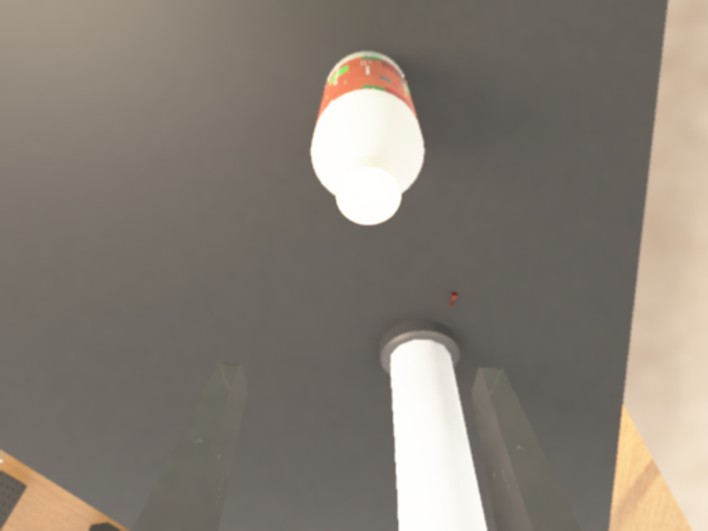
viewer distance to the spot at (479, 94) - 32.2 cm.
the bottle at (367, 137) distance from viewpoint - 21 cm.
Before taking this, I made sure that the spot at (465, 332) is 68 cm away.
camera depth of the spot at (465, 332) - 68 cm.
